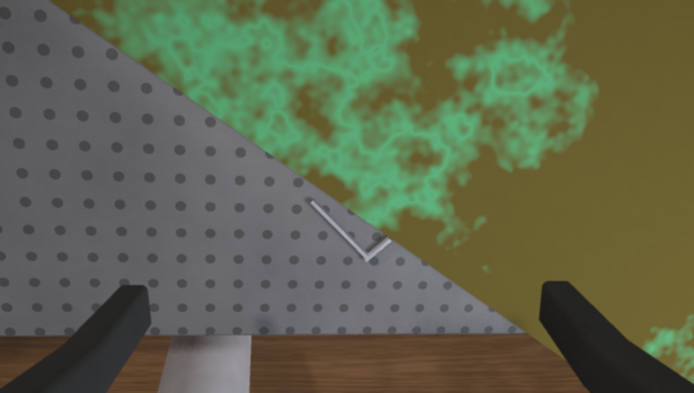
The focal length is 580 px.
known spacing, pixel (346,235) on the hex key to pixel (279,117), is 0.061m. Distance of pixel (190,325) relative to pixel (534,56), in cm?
19.5 cm

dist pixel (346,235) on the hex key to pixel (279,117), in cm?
6.1 cm

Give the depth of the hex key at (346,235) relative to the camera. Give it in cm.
26.2 cm from the camera.

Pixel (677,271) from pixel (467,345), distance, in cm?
It comes to 85.2 cm.

